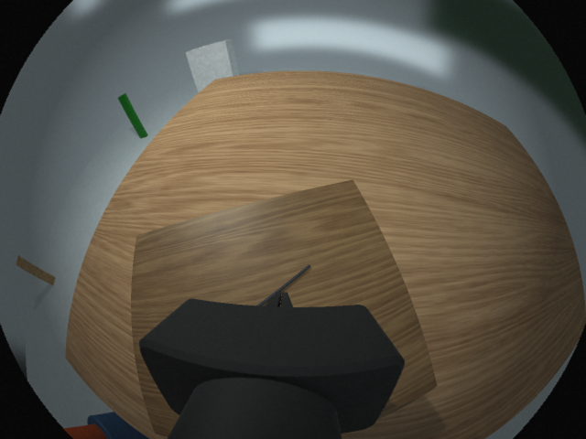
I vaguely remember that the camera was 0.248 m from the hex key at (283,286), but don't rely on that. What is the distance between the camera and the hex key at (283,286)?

0.201 m.

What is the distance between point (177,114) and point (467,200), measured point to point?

Around 0.783 m, point to point.

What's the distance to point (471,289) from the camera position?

Somewhere near 0.175 m.

